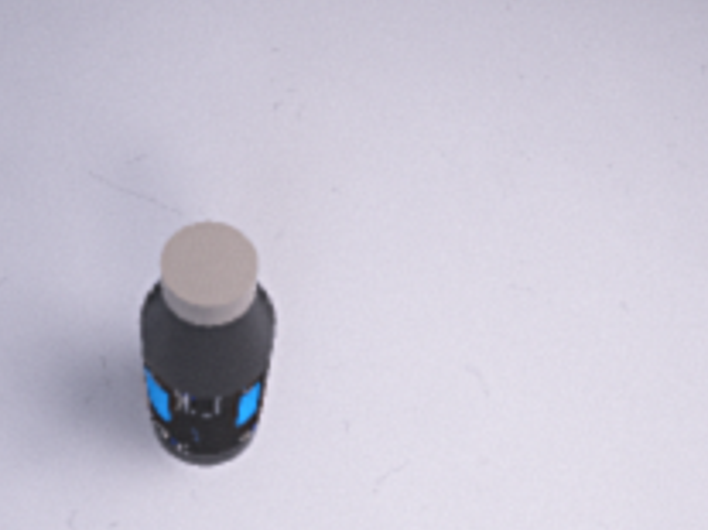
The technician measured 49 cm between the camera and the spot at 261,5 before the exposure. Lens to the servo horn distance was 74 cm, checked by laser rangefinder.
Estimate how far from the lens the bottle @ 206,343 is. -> 27.1 cm.
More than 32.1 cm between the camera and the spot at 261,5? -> yes
